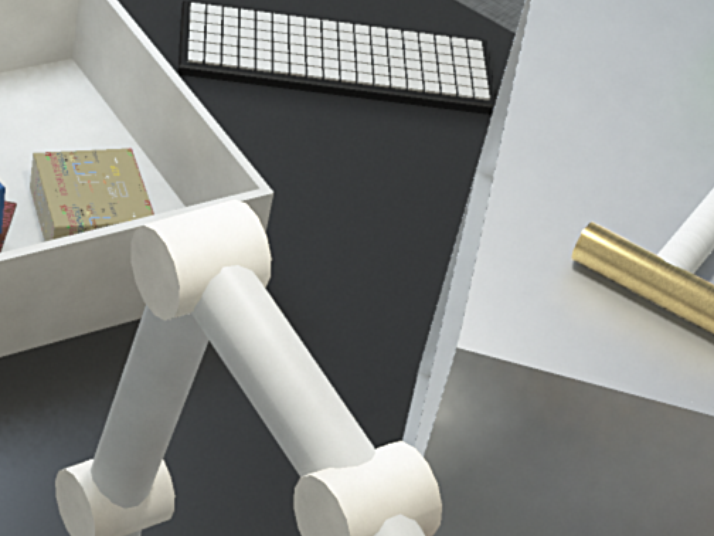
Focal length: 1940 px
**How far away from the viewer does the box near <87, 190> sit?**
roughly 73.7 in

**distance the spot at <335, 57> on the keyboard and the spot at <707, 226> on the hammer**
roughly 39.5 in

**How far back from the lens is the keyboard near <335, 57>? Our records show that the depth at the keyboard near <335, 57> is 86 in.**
86 in

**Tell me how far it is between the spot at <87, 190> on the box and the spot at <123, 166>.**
roughly 2.2 in

